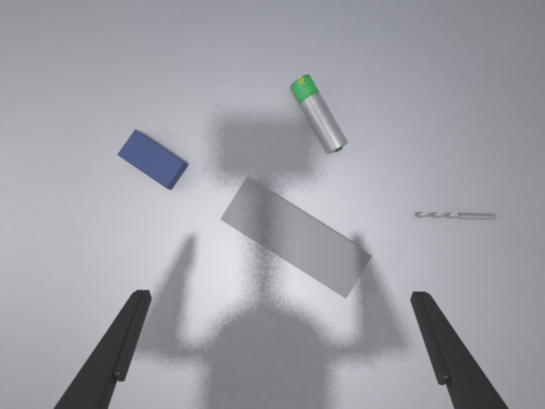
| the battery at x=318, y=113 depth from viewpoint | 232 millimetres |
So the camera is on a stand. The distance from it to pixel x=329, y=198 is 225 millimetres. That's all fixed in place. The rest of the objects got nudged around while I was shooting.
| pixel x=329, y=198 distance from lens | 225 millimetres |
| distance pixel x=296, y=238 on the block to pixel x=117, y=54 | 153 millimetres |
